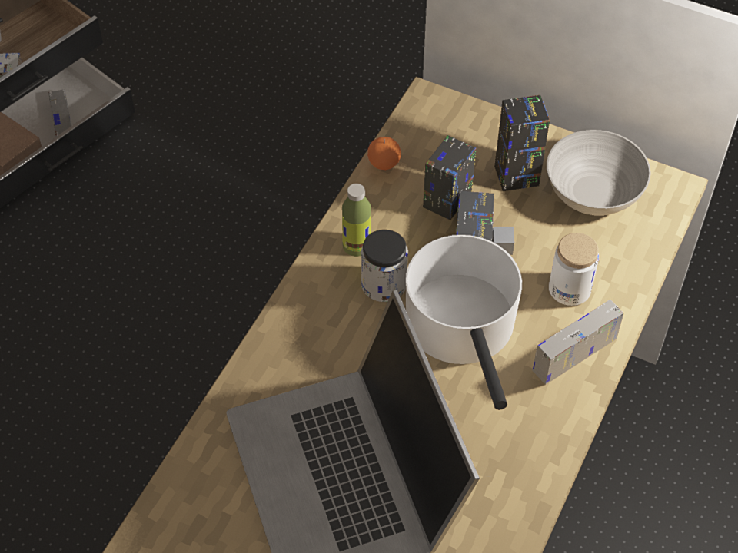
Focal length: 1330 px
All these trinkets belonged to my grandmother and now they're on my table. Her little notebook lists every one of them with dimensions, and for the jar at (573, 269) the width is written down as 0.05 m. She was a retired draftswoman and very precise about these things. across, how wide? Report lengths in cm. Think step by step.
Real span ≈ 5.0 cm (given)
So the width is 5.0 cm.
